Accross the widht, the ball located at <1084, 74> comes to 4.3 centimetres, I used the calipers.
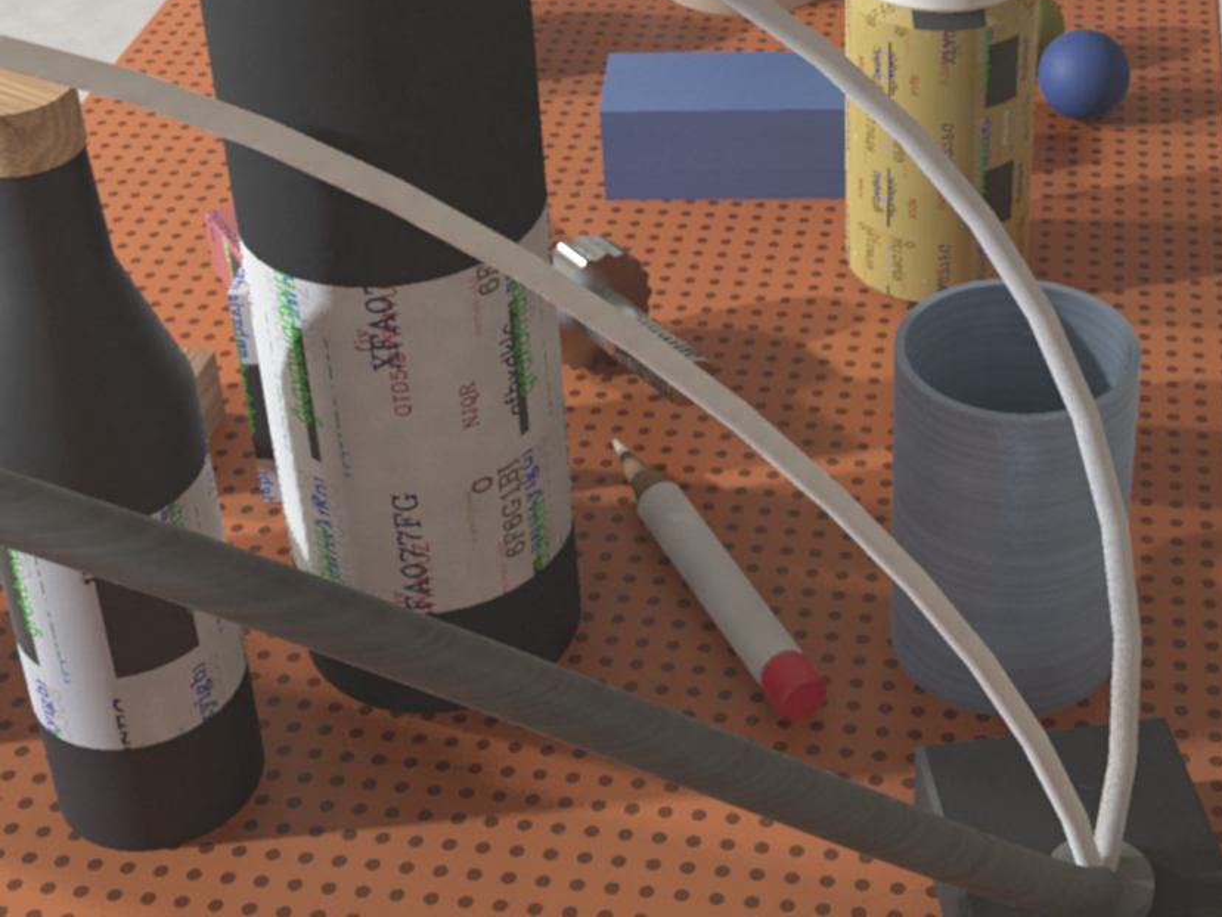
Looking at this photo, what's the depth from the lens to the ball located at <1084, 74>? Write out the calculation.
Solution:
Physical span ≈ 4.3 cm (your figure)
Opposite edges: (1052, 106), (1116, 42)
Span in pixels = √((1116 - 1052)² + (106 - 42)²) = 91 px
Focal length ≈ 2240 px
Depth = focal length × physical span / span in pixels = 2240 × 4.3 / 91 = 105.8 cm
